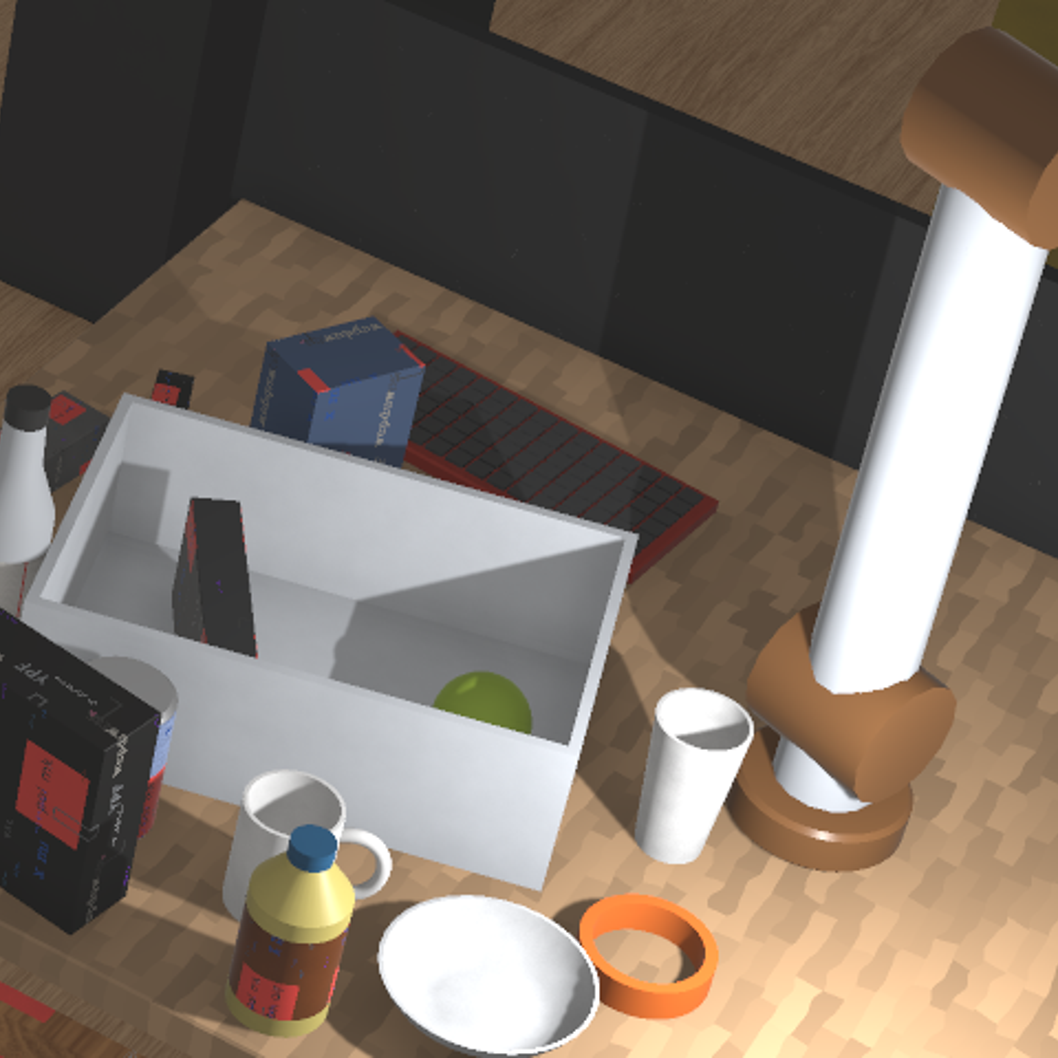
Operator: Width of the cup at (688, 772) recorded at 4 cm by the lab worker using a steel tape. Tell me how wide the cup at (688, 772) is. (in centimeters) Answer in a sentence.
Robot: You said it's 4 cm.
